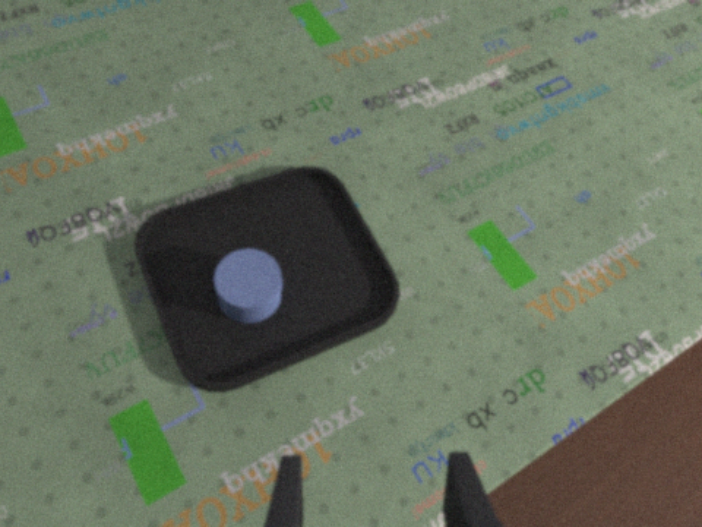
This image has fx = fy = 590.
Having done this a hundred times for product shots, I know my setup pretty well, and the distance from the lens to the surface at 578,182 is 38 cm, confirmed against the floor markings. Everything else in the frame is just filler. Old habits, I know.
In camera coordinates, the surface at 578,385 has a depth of 31.2 cm.
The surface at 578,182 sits 38 cm from the camera.
